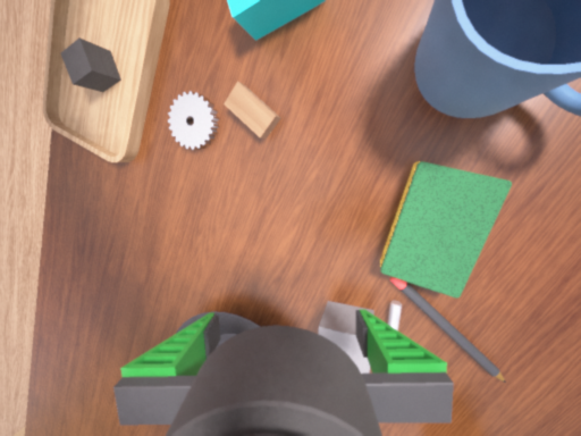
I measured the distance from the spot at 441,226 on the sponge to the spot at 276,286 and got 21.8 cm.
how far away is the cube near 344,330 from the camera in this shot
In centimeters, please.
27.8 cm

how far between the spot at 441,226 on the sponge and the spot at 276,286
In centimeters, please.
21.8 cm

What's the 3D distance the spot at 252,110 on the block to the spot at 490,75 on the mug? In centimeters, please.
22.5 cm

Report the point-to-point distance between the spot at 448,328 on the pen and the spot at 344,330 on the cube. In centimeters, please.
11.8 cm

